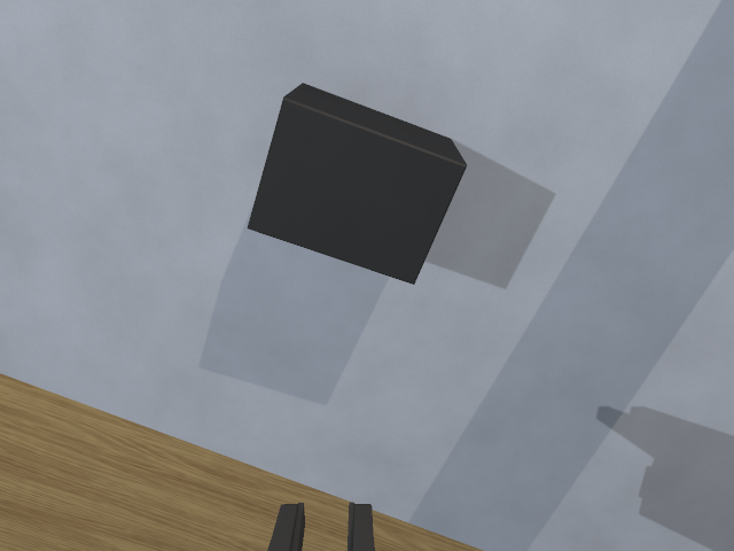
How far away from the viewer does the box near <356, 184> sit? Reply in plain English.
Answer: The box near <356, 184> is at a depth of 7.8 inches.
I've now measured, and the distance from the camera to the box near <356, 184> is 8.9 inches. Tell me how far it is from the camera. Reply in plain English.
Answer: The box near <356, 184> sits 8.9 inches from the camera.
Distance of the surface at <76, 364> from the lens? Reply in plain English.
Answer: Relative to the camera, the surface at <76, 364> sits at a depth of 13.4 inches.
